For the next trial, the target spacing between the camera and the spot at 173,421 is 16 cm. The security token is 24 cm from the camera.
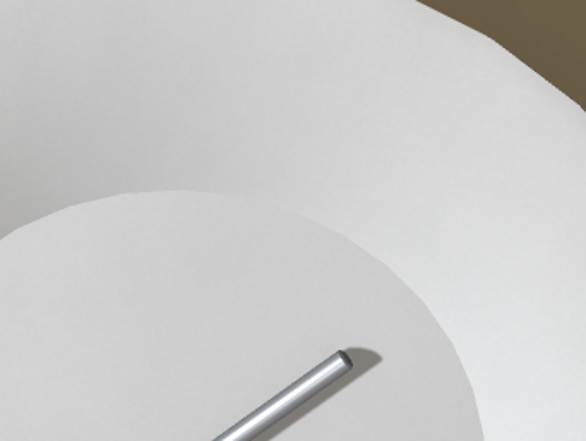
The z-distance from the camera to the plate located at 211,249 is 16.5 cm.
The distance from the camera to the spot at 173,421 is 17.5 cm.
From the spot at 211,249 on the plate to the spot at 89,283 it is 2 cm.
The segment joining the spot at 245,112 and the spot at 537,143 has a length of 4.2 cm.
